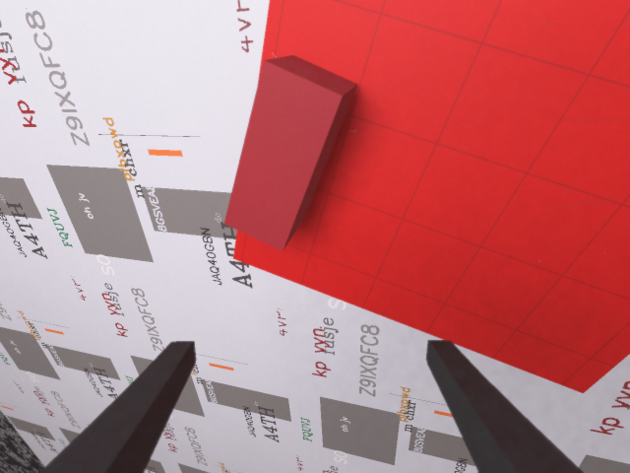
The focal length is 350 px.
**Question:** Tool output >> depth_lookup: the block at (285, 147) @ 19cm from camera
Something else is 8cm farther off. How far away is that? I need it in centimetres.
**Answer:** 27cm.

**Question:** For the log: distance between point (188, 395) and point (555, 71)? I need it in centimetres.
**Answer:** 47cm.

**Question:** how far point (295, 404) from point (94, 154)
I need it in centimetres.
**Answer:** 31cm.

